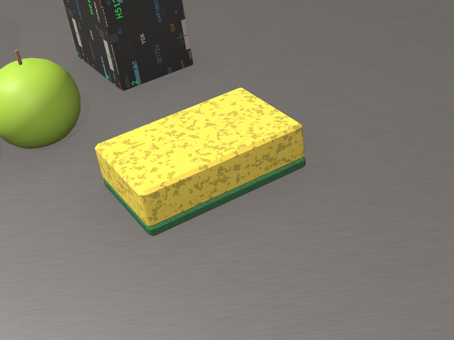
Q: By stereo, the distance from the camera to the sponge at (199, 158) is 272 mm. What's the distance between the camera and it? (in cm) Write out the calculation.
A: Depth ≈ 27.2 cm (as stated)
No estimate is needed, so the answer is 27.2 cm.
